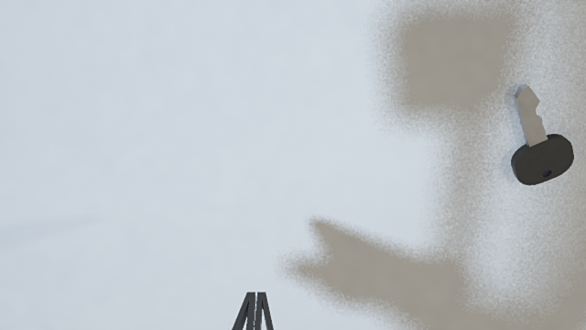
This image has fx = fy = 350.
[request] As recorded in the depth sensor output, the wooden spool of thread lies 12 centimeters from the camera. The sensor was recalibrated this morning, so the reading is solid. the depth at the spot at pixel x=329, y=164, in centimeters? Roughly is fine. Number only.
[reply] 15
